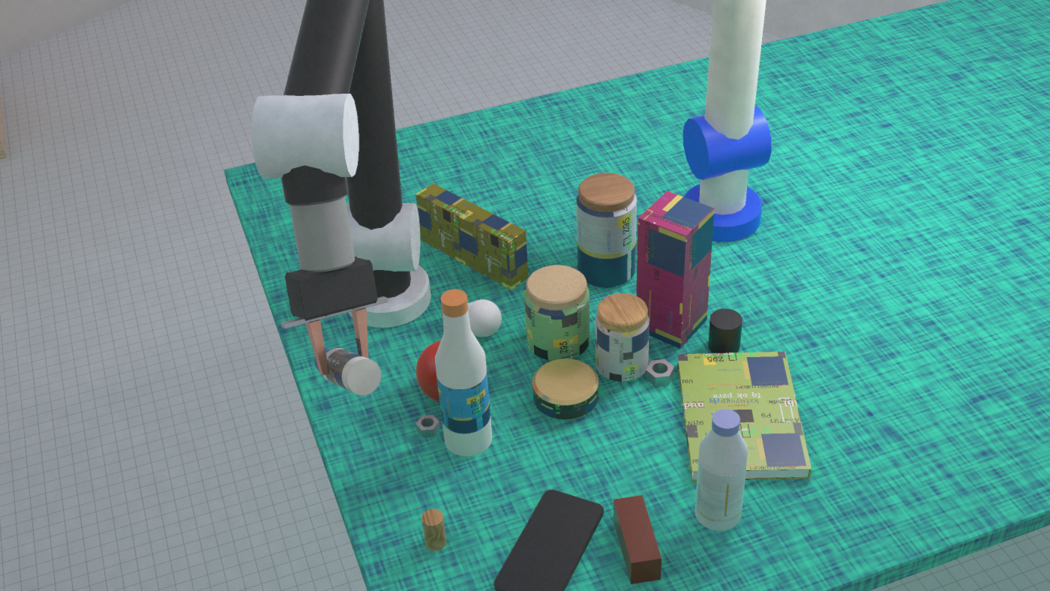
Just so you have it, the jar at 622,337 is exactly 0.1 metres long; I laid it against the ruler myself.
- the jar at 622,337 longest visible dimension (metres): 0.1
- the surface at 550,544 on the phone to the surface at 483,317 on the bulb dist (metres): 0.3
